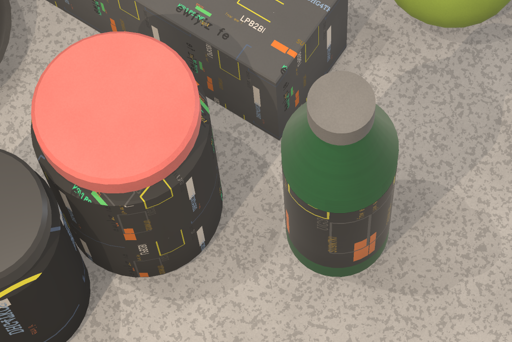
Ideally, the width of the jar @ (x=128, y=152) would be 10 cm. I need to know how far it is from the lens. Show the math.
Physical size ≈ 8.1 cm
Edge pixels: (41, 168), (213, 140)
Apparent size = sqrt((213 - 41)^2 + (168 - 140)^2) = 174 px
Focal length ≈ 1500 px
Distance from the camera = focal length * physical size / apparent size = 1500 * 8.1 / 174 = 69.8 cm
